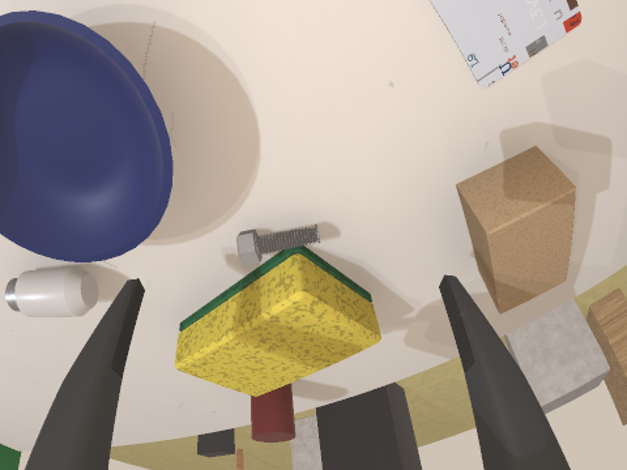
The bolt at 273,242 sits 138 mm from the camera.
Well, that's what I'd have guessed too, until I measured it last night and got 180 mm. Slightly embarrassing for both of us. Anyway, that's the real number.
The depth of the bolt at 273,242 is 180 mm.
